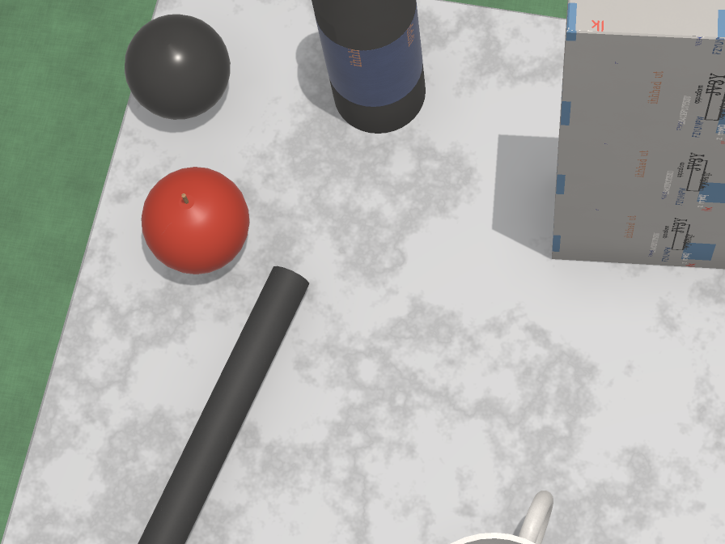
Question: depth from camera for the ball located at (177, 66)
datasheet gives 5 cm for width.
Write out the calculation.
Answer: Actual span: about 5.0 cm (your figure)
Edge pixels: (130, 90), (224, 43)
Apparent span = sqrt((224 - 130)^2 + (90 - 43)^2) = 105 px
Focal length: about 1670 px
Depth = focal length * actual span / apparent span = 1670 * 5.0 / 105 = 79.5 cm
